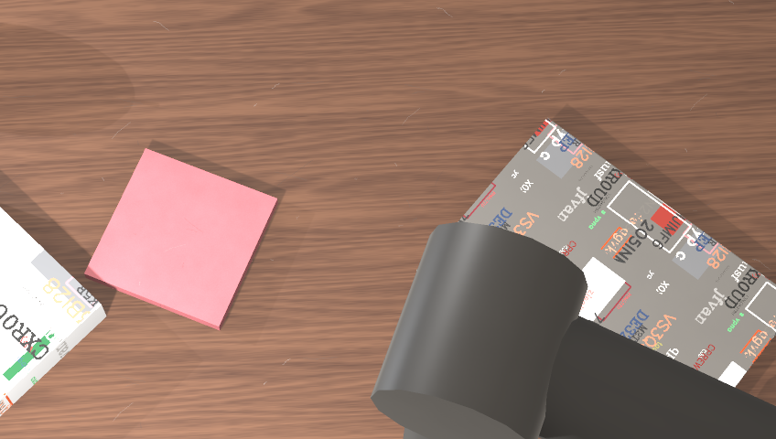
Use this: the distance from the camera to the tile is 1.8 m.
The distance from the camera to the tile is 1.8 m.
